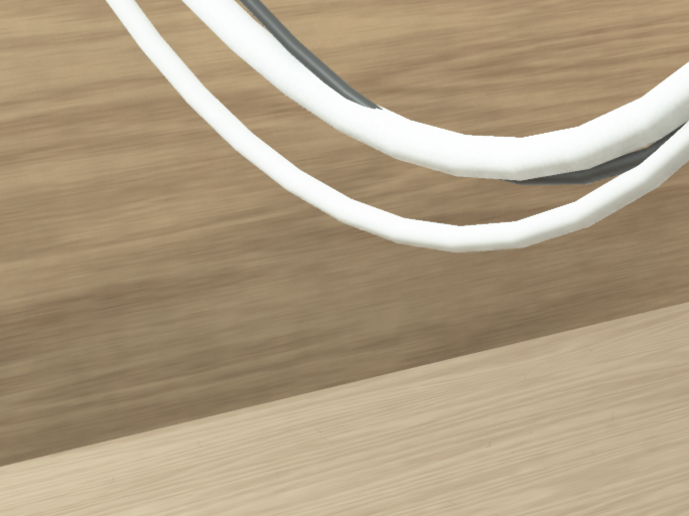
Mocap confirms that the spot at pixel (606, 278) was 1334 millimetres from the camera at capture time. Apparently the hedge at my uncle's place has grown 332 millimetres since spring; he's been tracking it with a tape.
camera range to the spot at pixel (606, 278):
1334 millimetres
